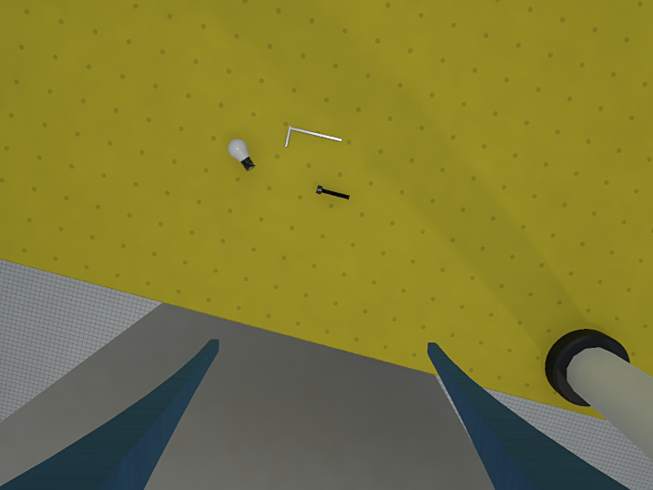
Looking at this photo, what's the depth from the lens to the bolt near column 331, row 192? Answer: 0.436 meters
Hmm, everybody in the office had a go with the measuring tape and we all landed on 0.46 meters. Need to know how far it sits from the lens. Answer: 0.46 meters
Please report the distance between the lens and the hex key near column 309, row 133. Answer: 0.452 meters
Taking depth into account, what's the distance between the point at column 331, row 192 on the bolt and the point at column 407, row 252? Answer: 0.118 meters
